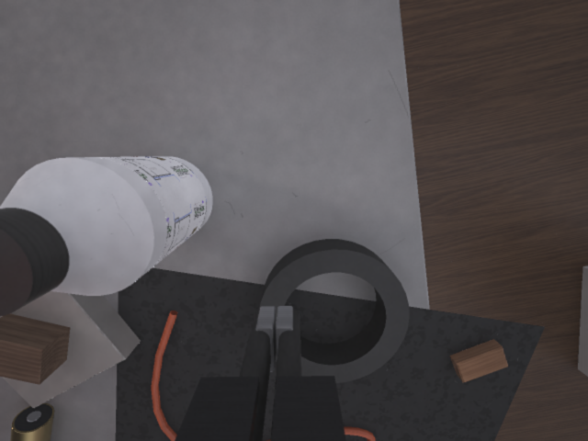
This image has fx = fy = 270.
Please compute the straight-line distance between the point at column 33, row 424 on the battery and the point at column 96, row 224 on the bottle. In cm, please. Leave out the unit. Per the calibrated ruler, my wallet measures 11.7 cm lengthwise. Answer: 25.4
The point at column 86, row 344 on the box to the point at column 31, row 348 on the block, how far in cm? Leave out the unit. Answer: 3.2
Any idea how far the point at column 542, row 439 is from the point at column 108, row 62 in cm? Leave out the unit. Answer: 193.5
